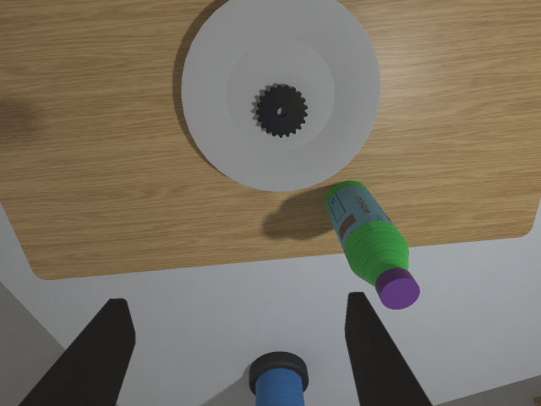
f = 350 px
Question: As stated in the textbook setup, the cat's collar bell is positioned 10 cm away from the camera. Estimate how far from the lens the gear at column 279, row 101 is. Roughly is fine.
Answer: I'd say 34 cm.

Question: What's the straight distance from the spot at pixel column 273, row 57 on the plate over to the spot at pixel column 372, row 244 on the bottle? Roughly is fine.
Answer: approx 20 cm

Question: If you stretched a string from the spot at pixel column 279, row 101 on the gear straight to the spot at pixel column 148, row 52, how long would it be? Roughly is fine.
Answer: Estimated: 13 cm.

